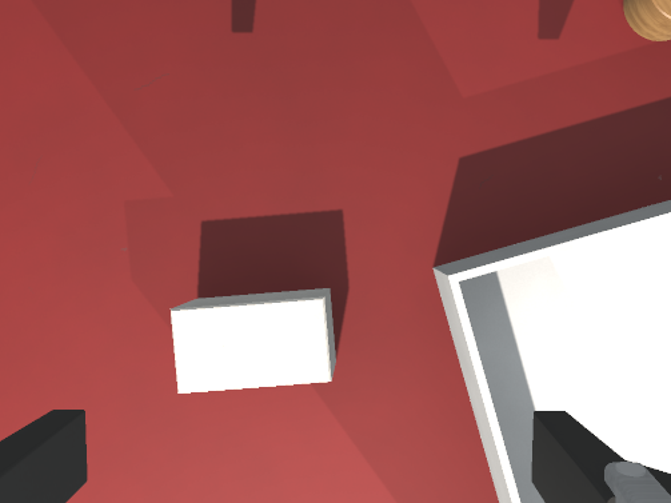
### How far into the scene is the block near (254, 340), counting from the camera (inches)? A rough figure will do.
9

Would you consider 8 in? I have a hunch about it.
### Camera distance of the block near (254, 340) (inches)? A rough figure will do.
9

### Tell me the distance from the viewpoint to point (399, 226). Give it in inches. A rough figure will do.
10

